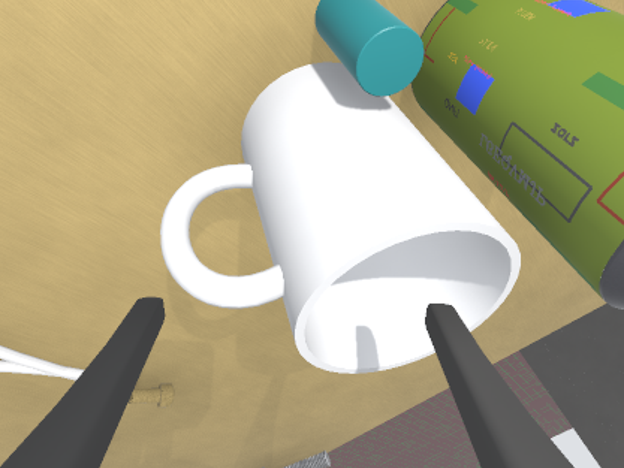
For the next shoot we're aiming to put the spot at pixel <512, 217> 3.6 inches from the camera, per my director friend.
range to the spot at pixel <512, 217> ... 11.4 inches.
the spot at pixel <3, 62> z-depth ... 5.7 inches.
